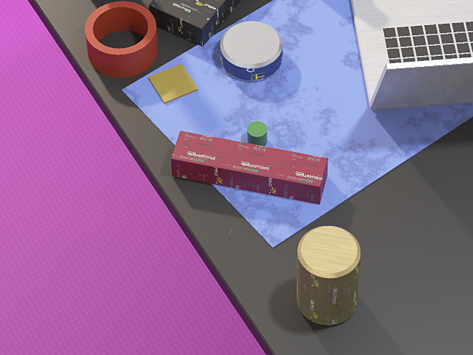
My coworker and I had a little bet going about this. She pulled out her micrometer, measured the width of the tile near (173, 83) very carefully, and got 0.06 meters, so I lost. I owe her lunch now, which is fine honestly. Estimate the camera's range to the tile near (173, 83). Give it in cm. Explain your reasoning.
Physical size = 6.0 cm (your figure)
Opposite edges: (156, 90), (189, 76)
Apparent size = √((189 − 156)² + (90 − 76)²) = 36 px
Focal length ≈ 1730 px
Depth = focal length × physical size ÷ apparent size = 1730 × 6.0 ÷ 36 = 288.3 cm
